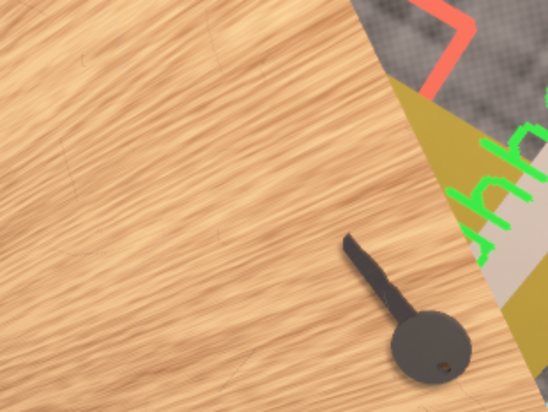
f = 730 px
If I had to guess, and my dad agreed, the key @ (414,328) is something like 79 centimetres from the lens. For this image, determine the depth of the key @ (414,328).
21 centimetres
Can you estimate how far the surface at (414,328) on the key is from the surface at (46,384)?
14 centimetres
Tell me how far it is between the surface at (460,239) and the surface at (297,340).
6 centimetres
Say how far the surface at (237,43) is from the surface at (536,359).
12 centimetres
